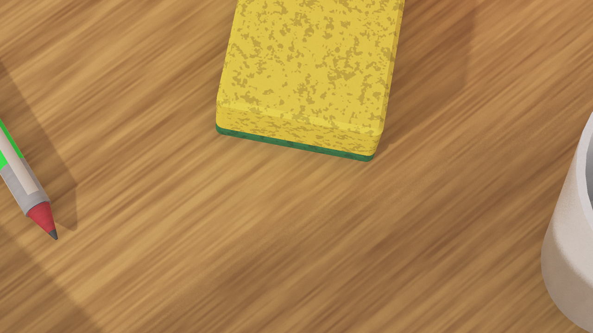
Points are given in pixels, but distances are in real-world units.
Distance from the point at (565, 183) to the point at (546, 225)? 74 millimeters
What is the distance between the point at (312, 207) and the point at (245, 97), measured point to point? 53 millimeters
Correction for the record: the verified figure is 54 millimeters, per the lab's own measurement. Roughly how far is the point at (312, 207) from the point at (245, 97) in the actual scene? 54 millimeters
